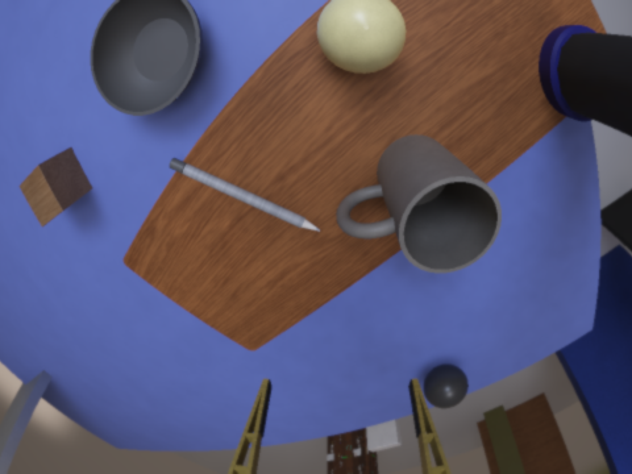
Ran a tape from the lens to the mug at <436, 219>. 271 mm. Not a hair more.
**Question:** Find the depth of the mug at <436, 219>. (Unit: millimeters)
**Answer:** 271

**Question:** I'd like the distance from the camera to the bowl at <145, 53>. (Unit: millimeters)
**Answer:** 229

